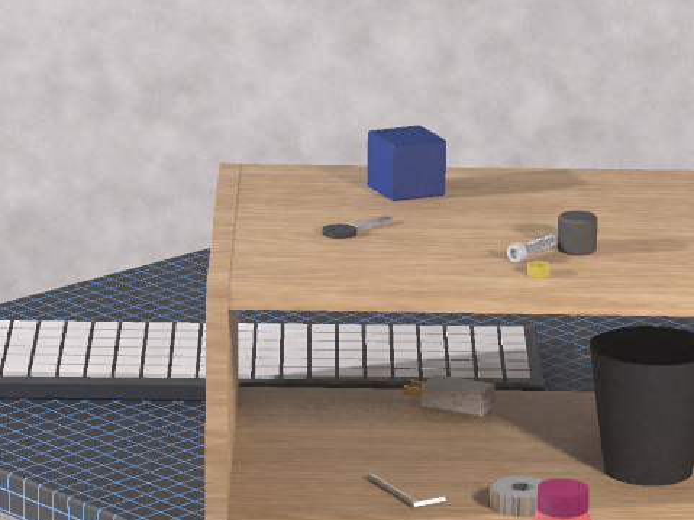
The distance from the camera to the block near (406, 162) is 2.83 meters.
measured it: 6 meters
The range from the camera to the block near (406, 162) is 6 meters.
